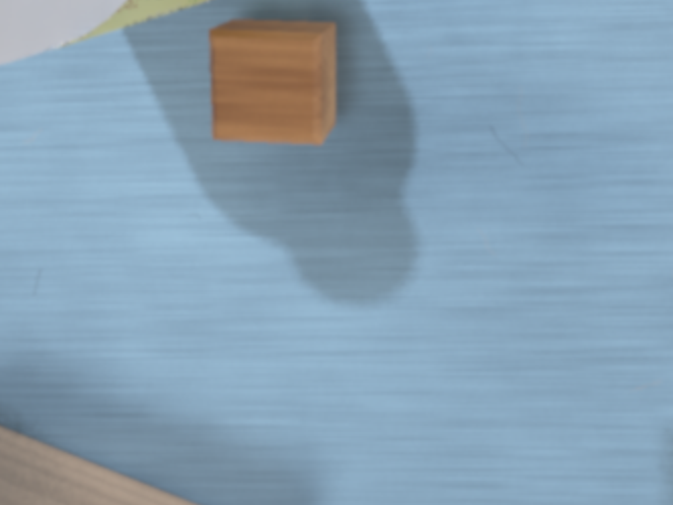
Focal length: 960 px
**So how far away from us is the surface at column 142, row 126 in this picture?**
The surface at column 142, row 126 sits about 24.2 centimeters away.

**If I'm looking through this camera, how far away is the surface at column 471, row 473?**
Approximately 26.2 centimeters.

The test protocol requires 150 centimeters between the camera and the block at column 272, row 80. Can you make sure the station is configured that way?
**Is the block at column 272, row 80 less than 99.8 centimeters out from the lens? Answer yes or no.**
Yes.

